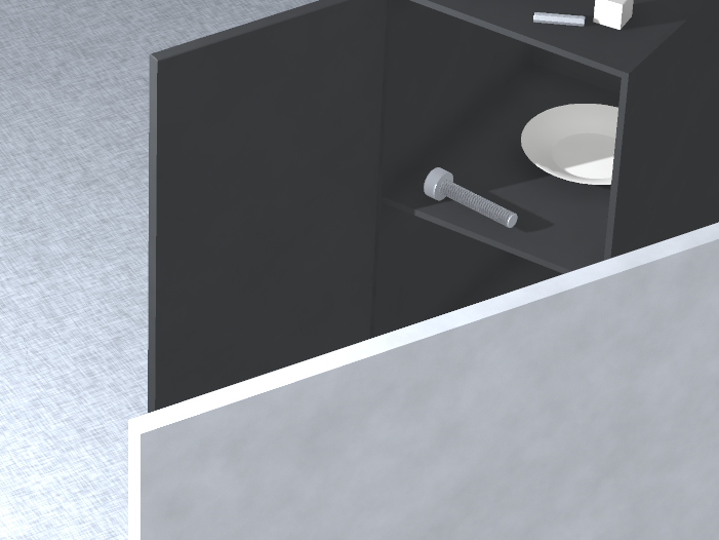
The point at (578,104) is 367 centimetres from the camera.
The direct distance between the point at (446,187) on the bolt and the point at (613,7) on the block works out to 29 centimetres.
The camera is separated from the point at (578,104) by 367 centimetres.
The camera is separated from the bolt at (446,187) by 354 centimetres.
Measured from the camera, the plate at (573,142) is 364 centimetres away.
